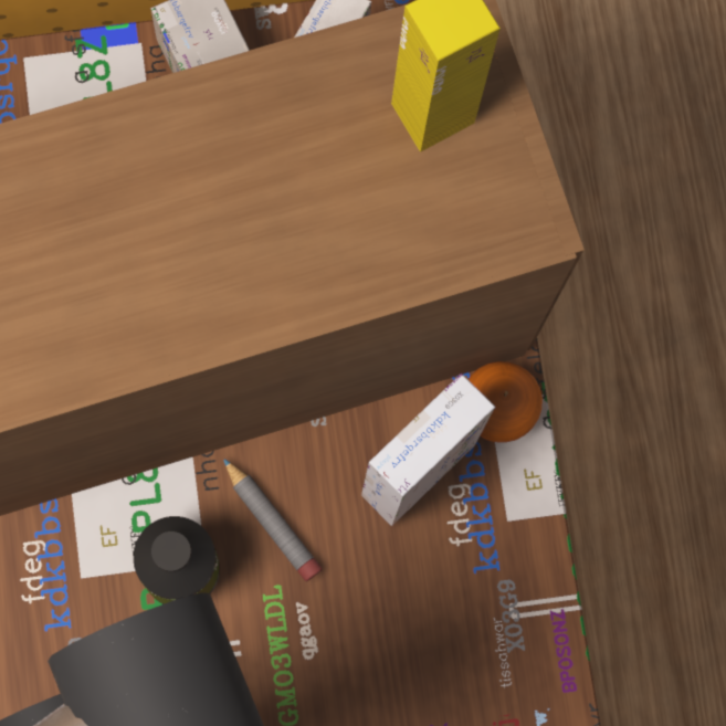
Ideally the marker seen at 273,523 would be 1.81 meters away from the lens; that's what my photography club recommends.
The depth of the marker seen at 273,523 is 1.68 meters.
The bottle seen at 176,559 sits 1.55 meters from the camera.
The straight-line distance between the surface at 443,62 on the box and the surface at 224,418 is 0.43 meters.
